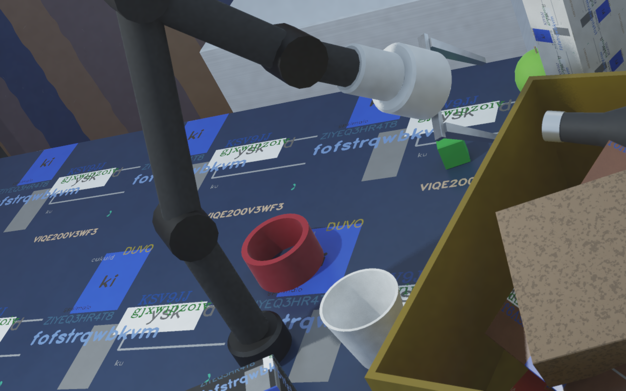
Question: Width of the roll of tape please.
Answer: Roughly 9 cm.

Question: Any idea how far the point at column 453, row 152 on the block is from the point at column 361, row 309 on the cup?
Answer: Roughly 28 cm.

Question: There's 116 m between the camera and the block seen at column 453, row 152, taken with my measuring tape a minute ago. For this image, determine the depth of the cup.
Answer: Roughly 99 cm.

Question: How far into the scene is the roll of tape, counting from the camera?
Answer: Roughly 110 cm.

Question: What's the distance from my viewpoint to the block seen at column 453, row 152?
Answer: 116 m can't be right. It looks like about 116 cm.

